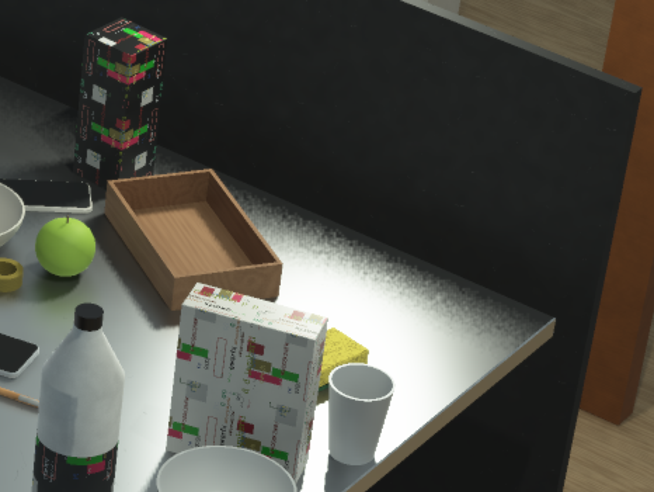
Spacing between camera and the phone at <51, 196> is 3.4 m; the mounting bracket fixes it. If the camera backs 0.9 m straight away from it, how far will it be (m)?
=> 4.3 m
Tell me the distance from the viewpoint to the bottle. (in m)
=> 2.79 m
